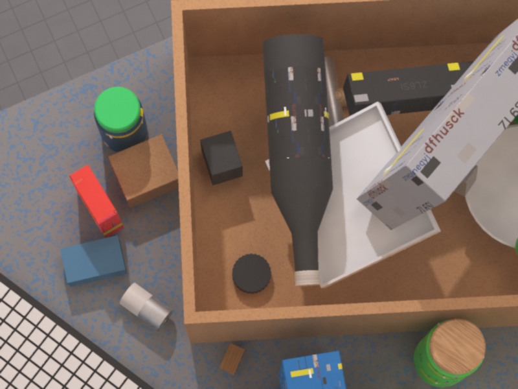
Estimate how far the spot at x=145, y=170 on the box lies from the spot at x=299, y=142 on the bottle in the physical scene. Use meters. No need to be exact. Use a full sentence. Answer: Measured in 3D, the distance from the spot at x=299, y=142 on the bottle to the spot at x=145, y=170 on the box is 0.2 m.
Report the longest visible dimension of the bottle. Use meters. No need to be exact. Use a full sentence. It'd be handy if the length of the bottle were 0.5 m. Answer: The overall length of the bottle works out to 0.3 m.
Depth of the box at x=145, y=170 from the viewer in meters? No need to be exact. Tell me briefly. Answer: The depth of the box at x=145, y=170 is 1.7 m.
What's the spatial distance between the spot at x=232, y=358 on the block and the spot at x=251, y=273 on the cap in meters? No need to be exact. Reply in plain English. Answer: Straight-line distance, the spot at x=232, y=358 on the block to the spot at x=251, y=273 on the cap: 0.1 m.
